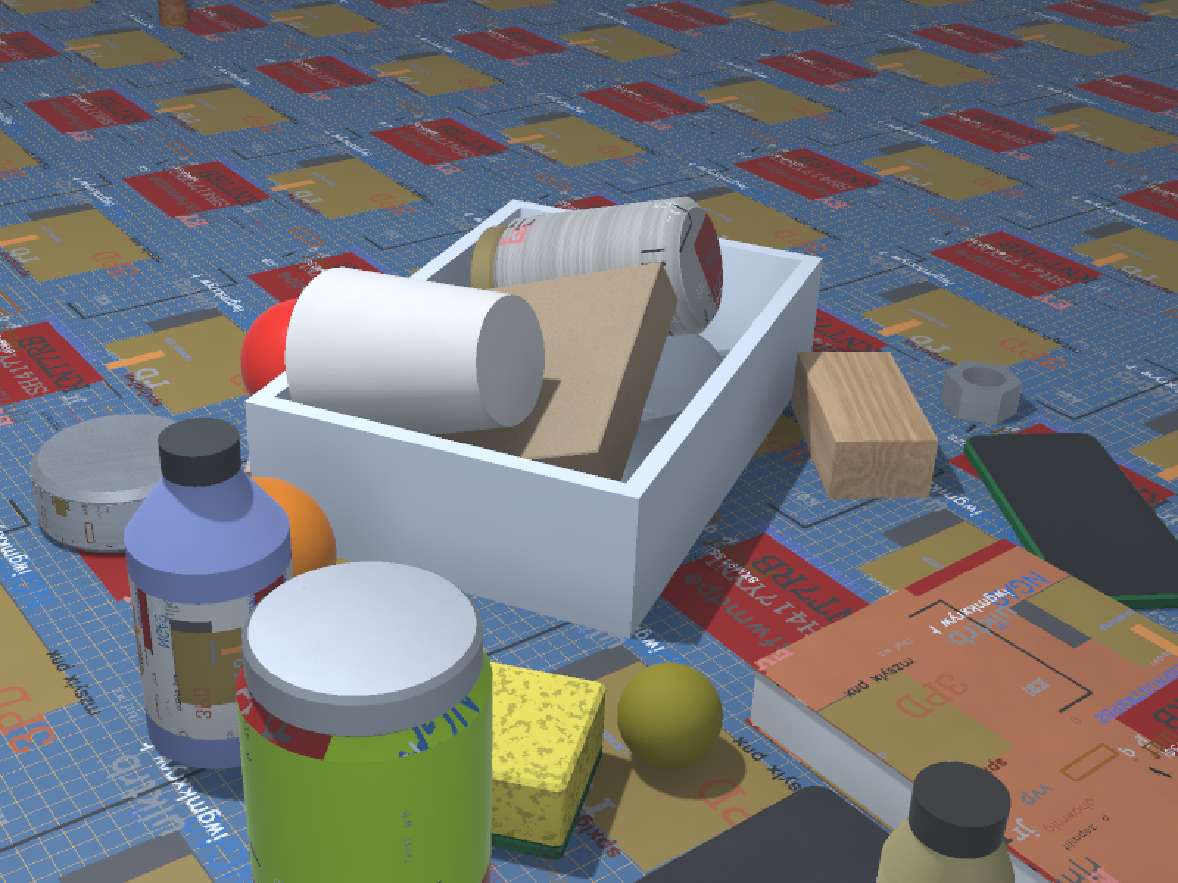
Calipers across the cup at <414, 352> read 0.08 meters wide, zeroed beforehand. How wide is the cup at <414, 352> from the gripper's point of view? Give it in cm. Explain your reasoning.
Real span ≈ 8.0 cm (from the question)
So the width is 8.0 cm.
